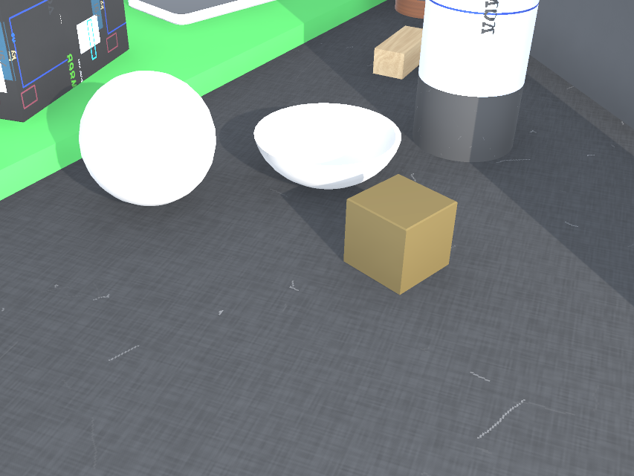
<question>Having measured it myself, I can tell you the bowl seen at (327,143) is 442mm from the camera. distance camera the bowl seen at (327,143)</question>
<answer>442mm</answer>
